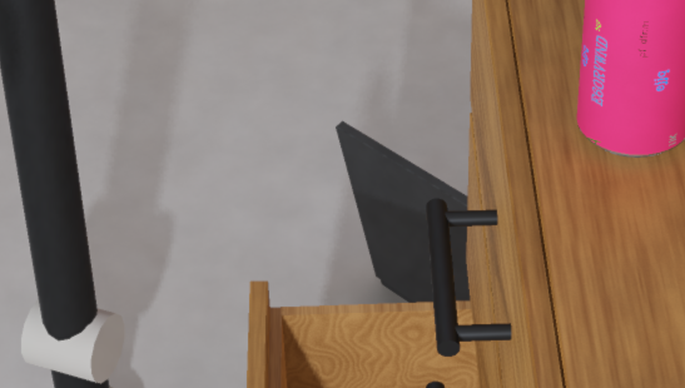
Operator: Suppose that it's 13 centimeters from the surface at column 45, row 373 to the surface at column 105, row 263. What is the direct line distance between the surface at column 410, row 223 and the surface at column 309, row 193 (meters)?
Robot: 0.23 m
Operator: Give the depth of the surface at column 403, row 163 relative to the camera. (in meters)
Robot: 1.3 m
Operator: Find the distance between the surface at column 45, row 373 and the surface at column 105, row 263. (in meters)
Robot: 0.13 m
